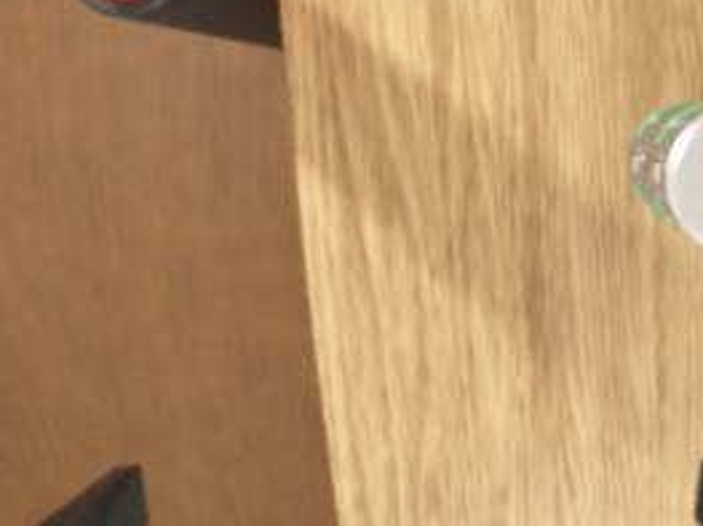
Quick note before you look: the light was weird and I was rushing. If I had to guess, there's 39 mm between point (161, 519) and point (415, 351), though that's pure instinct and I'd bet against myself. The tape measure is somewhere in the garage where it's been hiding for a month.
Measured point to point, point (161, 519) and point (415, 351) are 961 mm apart.
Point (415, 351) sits 532 mm from the camera.
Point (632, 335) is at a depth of 511 mm.
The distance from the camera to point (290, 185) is 1195 mm.
